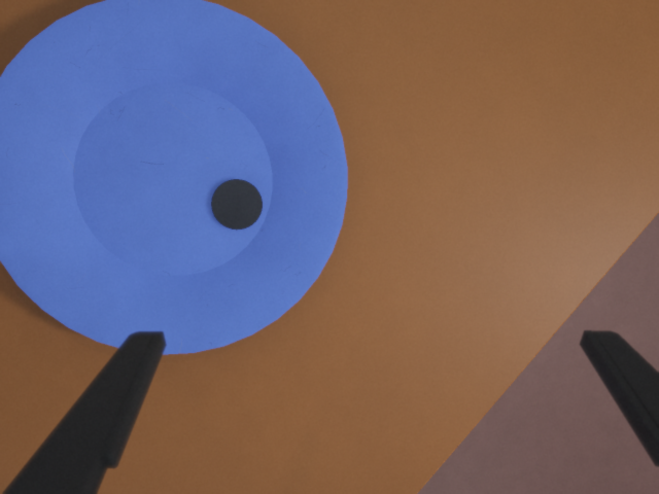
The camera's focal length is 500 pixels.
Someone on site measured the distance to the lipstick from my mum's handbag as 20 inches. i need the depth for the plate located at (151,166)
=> Estimated at 9.3 inches.
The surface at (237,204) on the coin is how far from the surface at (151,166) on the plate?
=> 1.7 inches or so.
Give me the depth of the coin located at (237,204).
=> It's about 9.6 inches away.
